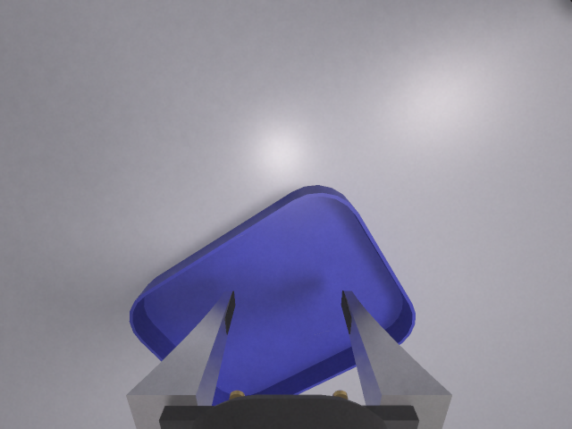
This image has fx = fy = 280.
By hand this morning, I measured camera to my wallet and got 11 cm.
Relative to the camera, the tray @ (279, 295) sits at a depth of 19 cm.
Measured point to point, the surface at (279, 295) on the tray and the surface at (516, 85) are 19 cm apart.
